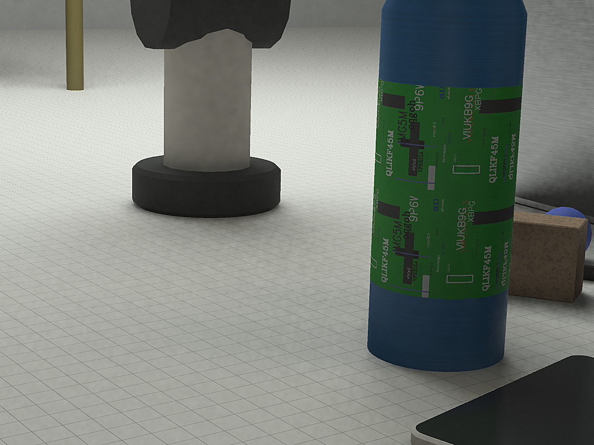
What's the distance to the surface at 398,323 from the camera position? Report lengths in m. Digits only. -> 0.621
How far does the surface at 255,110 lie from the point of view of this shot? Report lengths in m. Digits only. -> 1.706
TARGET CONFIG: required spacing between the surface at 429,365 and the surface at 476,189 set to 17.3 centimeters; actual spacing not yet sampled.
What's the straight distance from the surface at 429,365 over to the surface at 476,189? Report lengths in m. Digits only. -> 0.097
